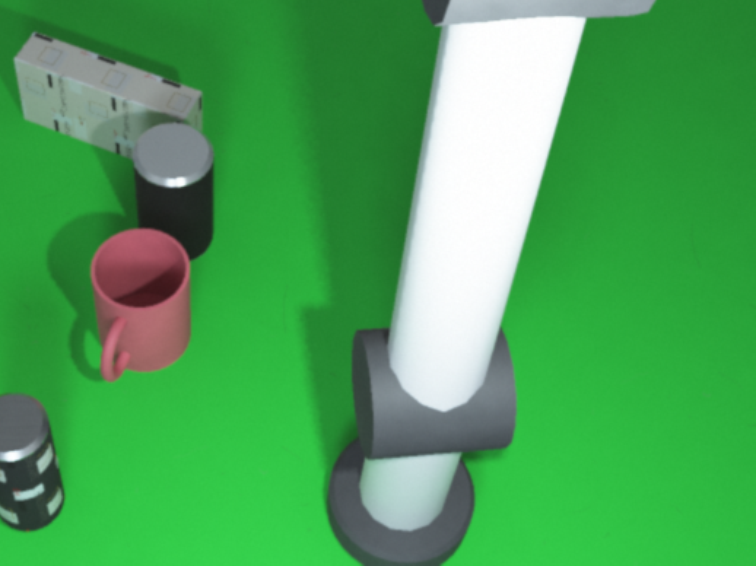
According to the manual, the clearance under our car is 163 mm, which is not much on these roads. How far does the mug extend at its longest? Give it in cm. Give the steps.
Distance ~ 109.5 cm
Edge pixels: (135, 229), (150, 371)
Span in the image = sqrt((150 - 135)**2 + (371 - 229)**2) = 143 px
Focal length ~ 1340 px
Physical span = distance * span in the image / focal length = 109.5 * 143 / 1340 = 11.7 cm
